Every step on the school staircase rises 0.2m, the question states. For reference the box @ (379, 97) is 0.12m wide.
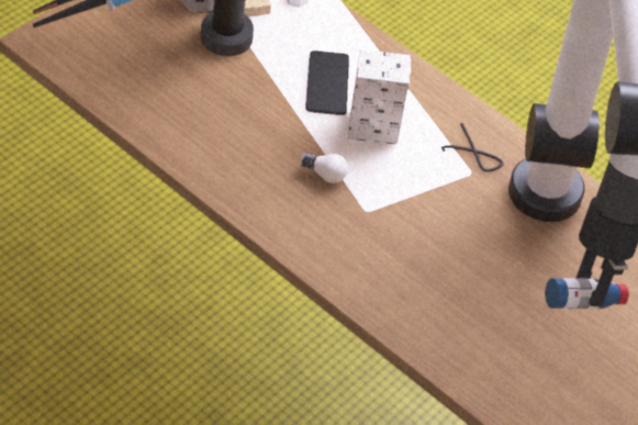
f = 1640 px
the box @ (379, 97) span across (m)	0.12
